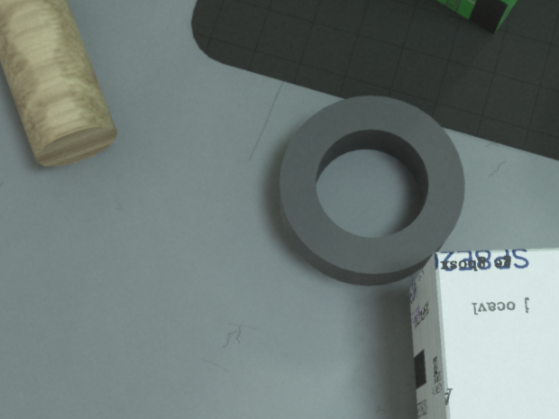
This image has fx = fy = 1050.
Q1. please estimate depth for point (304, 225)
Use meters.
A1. roughly 0.296 m

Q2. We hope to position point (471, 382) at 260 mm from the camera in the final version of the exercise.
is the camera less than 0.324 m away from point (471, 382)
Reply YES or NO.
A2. YES

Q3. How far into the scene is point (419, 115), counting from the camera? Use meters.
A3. roughly 0.304 m

